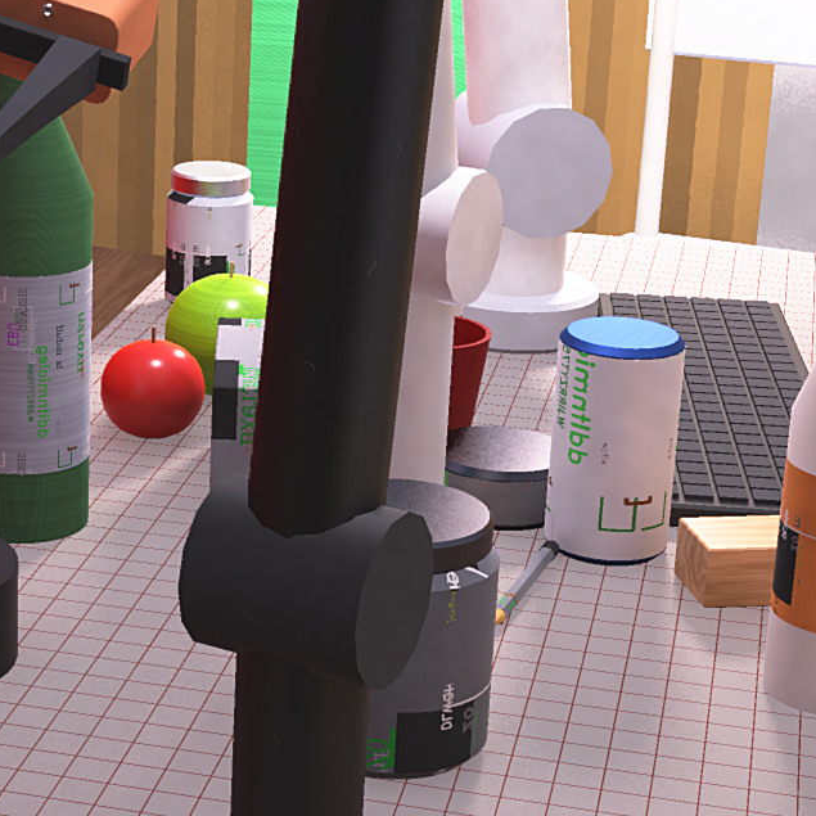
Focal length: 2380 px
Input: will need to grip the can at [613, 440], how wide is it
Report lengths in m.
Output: 0.06
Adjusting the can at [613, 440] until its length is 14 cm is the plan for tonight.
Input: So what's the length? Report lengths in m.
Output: 0.13
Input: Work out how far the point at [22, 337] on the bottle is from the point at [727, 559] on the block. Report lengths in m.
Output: 0.38
